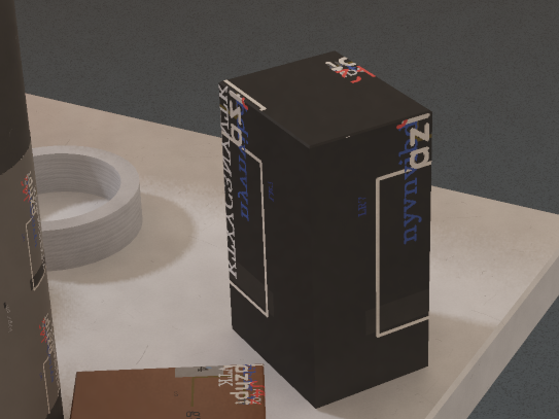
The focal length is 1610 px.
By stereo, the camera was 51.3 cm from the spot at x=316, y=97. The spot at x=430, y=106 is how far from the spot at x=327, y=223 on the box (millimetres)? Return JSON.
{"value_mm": 1760}
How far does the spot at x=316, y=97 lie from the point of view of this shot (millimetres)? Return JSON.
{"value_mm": 513}
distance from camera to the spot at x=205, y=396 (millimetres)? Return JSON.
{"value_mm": 495}
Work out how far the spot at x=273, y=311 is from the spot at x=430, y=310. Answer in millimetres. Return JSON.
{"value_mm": 71}
